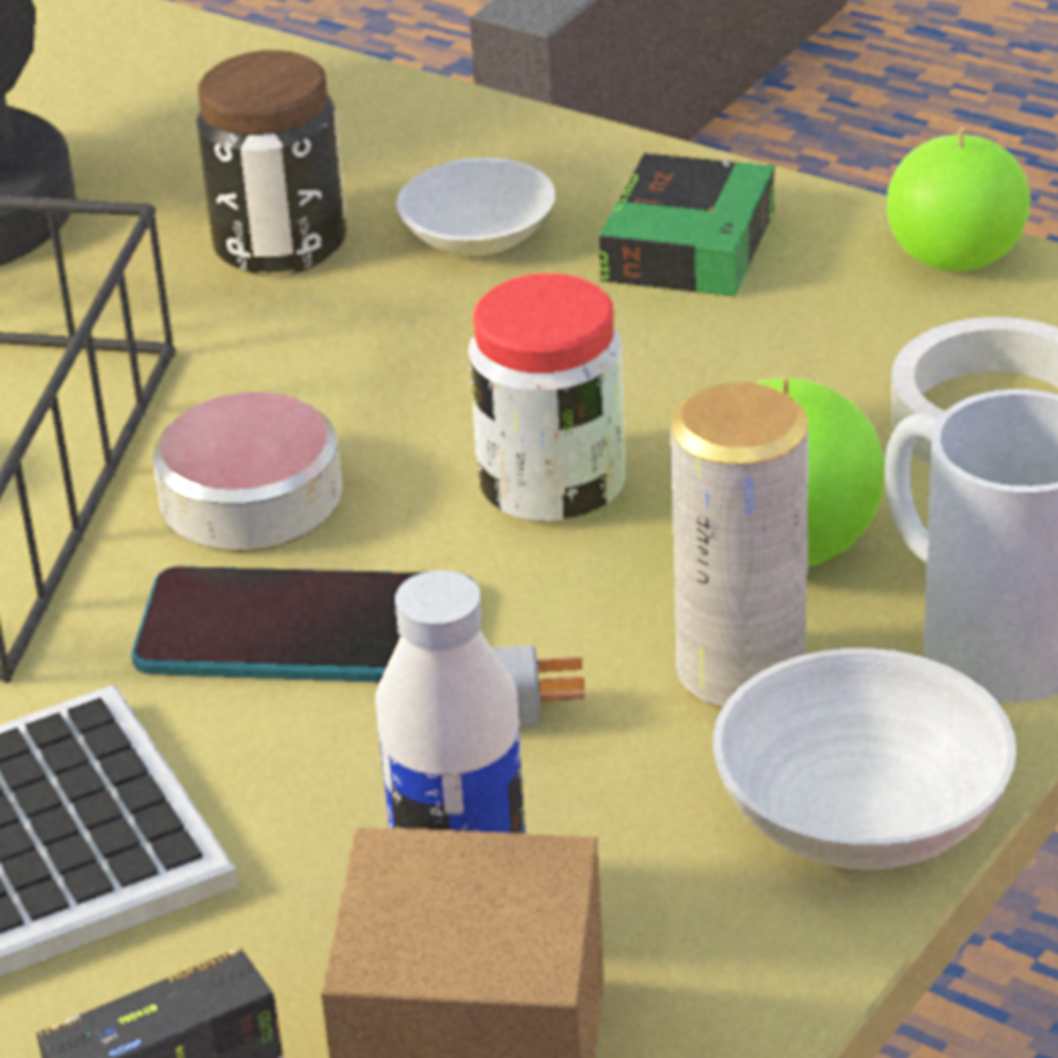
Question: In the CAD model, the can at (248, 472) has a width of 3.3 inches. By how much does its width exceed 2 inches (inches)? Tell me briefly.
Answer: That would be 1.3 inches.

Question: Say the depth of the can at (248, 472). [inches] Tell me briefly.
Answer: Depth: 54.6 inches.

